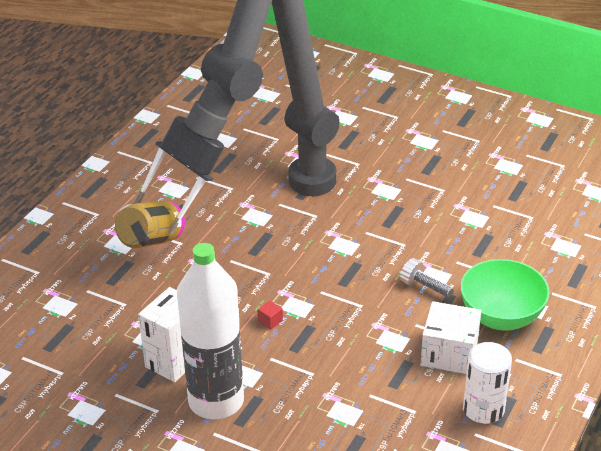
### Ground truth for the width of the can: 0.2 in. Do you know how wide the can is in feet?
0.2 in can't be right. It looks like about 0.2 feet.

